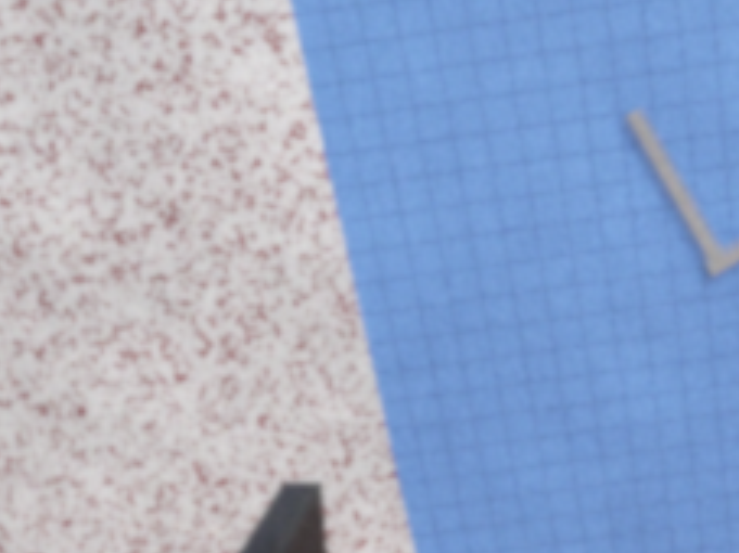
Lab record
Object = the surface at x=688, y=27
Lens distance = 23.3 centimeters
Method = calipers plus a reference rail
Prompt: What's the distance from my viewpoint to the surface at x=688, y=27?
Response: 23.3 centimeters.

